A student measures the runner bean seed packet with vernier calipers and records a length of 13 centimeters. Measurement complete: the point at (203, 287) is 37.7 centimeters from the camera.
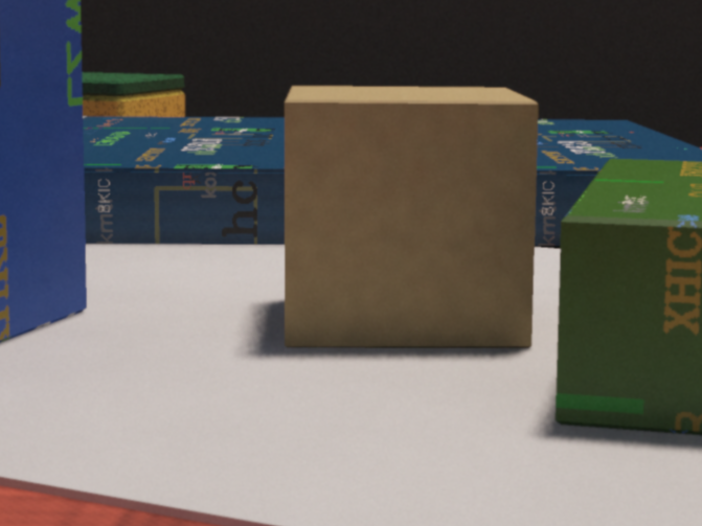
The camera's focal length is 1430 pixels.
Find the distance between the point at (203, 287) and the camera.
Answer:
37.7 centimeters
